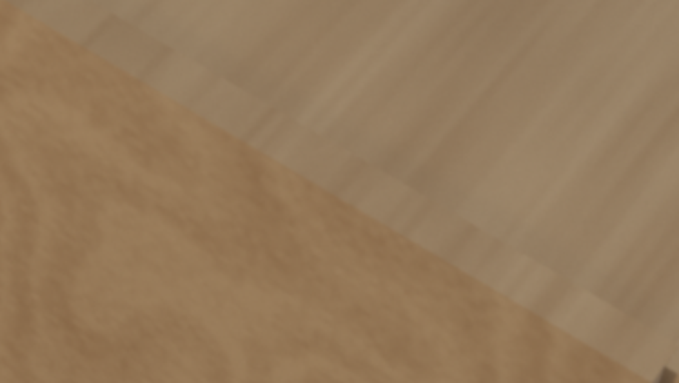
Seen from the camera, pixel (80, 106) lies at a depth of 35.6 centimeters.
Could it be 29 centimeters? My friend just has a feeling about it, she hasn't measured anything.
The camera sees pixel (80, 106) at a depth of 35.6 centimeters.
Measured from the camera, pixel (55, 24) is 34.9 centimeters away.
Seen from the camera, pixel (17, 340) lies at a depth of 40.4 centimeters.
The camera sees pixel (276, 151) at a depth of 34.1 centimeters.
